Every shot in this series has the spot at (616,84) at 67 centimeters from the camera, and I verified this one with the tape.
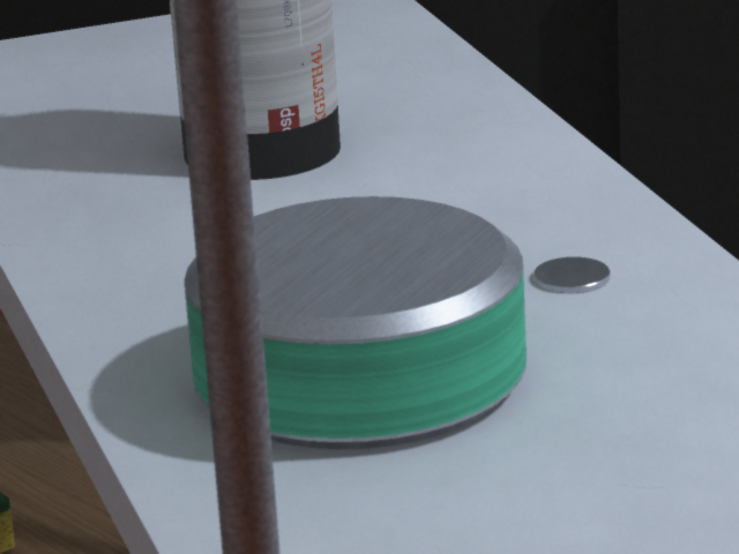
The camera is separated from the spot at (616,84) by 67 centimeters.
